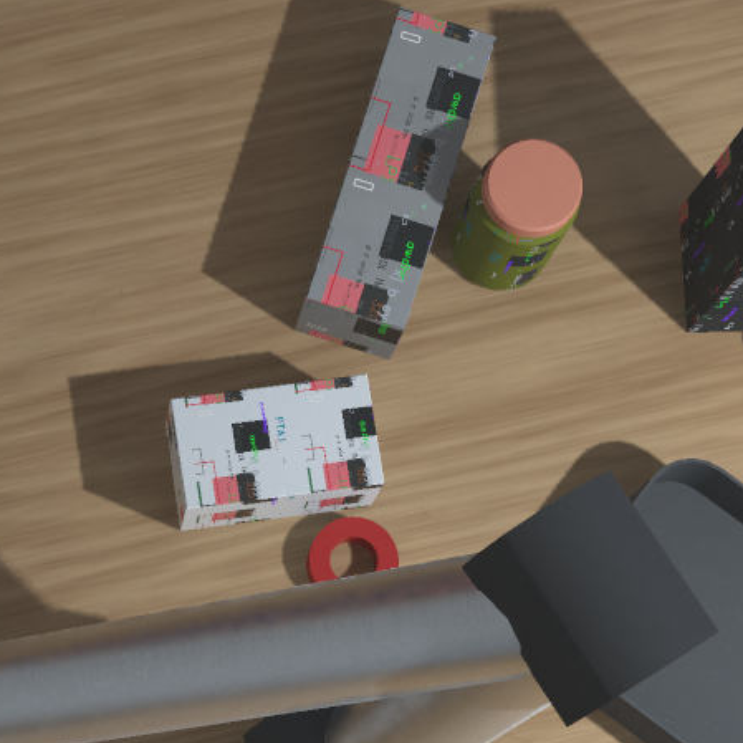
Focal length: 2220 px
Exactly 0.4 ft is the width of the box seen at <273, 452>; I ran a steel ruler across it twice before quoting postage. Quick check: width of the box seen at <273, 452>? 0.4 ft, going by the figure you gave.
